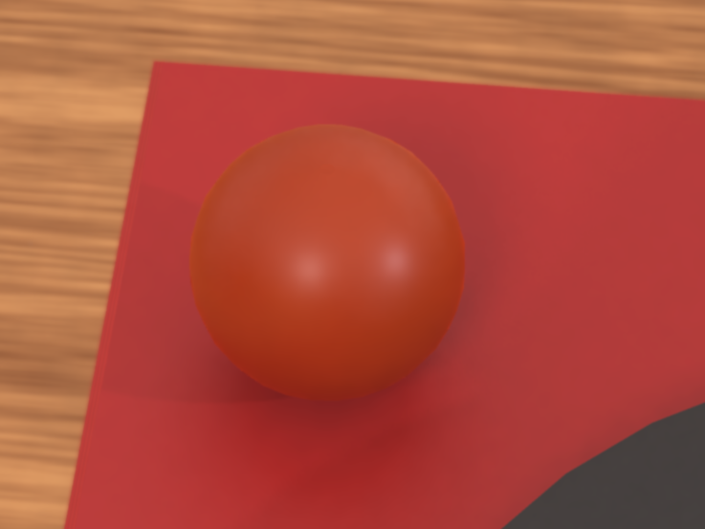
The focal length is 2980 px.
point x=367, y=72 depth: 151.5 cm.
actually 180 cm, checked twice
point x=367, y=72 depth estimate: 180 cm.
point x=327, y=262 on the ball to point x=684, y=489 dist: 6.9 cm.
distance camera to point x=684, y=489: 48.4 cm.
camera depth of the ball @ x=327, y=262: 48.6 cm.
